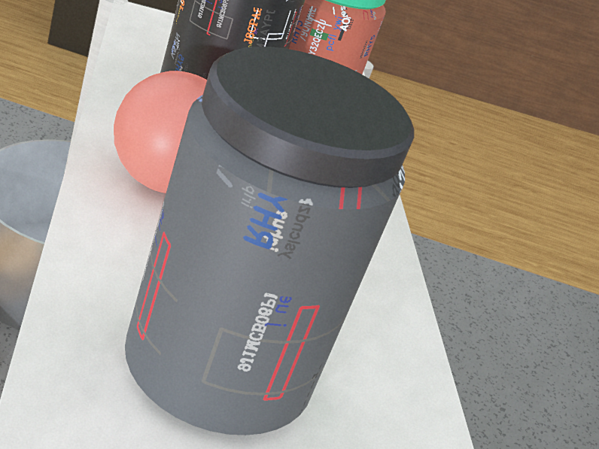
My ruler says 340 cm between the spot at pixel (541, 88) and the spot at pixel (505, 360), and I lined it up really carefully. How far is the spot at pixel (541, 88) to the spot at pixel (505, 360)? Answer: 340 cm.
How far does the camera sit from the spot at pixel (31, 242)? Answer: 113.1 cm.
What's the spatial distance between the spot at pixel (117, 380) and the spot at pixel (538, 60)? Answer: 436.4 cm.
